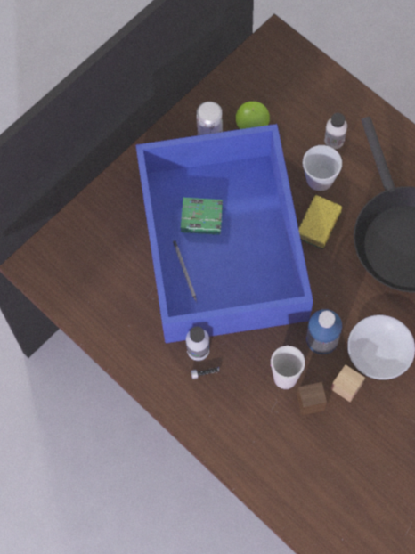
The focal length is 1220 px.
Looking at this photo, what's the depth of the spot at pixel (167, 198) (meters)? 2.64 meters
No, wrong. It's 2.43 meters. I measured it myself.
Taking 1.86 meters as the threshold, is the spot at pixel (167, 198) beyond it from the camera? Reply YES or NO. YES
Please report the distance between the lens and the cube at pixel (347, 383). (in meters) 2.25 meters
